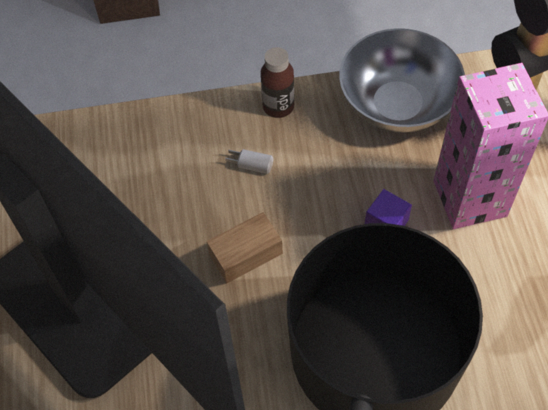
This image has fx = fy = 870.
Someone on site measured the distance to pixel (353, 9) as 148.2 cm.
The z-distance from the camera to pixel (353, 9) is 148.2 cm.
